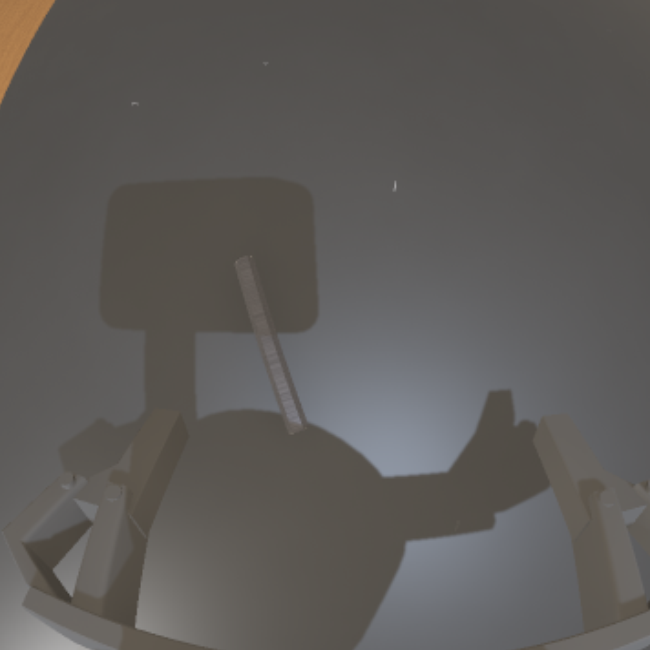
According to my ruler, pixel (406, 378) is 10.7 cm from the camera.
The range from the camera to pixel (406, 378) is 10.7 cm.
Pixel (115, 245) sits 11.1 cm from the camera.
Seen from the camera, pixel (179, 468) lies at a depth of 10.1 cm.
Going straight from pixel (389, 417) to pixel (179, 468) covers 5.9 cm.
